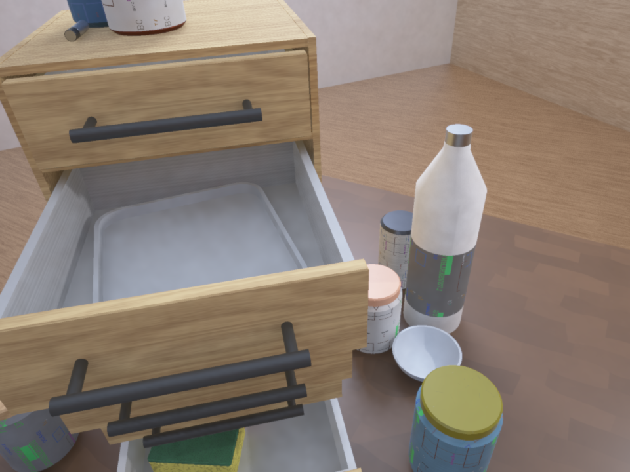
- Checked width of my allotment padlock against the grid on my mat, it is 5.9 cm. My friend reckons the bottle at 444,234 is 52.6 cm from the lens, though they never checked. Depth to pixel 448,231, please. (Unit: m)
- approximately 0.579 m
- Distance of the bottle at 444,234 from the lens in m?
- approximately 0.583 m
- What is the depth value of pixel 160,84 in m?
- approximately 0.385 m
